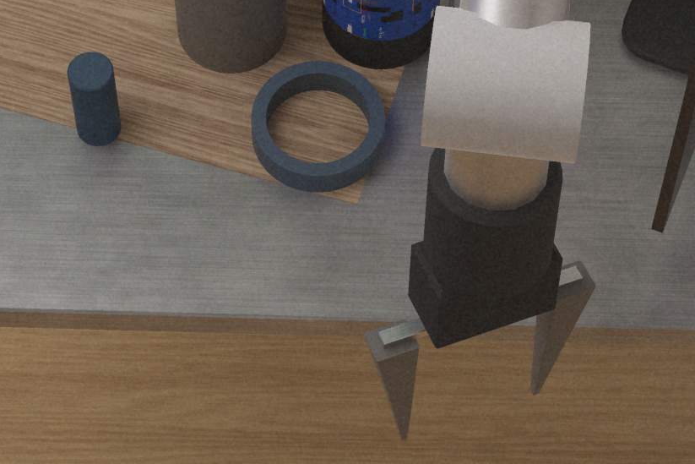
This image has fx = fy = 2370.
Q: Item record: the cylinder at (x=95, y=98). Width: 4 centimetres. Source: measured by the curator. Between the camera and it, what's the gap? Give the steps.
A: Actual size ≈ 4.0 cm (given)
Opposite edges: (72, 102), (117, 95)
Apparent size = √((117 - 72)² + (102 - 95)²) = 46 px
Depth = focal length · actual size / apparent size = 2370 · 4.0 / 46 = 206.1 cm
